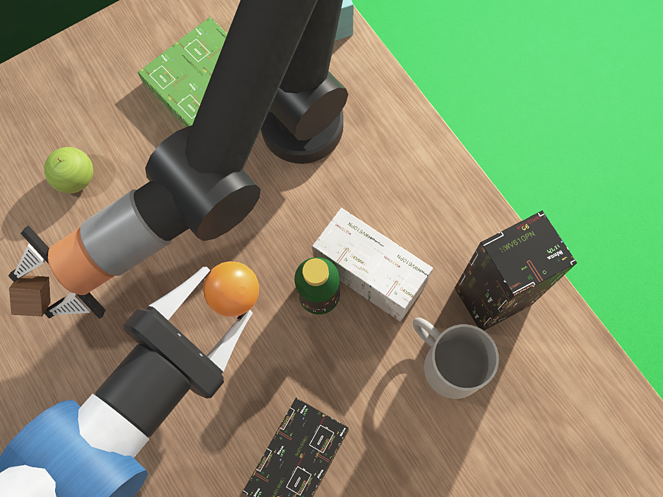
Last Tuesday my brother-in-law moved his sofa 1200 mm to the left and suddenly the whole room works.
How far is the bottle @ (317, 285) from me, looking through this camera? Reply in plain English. The bottle @ (317, 285) sits about 835 mm away.
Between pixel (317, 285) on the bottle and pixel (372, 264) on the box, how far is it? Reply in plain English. It comes to 78 mm.
